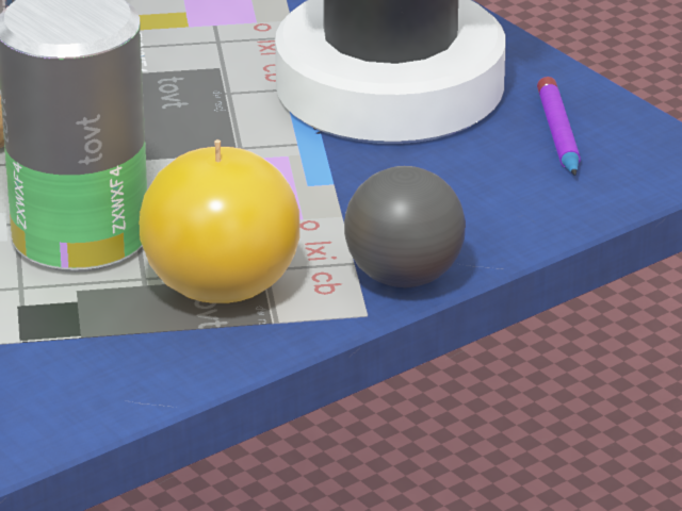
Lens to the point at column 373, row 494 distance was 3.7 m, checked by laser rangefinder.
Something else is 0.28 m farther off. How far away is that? 3.98 m
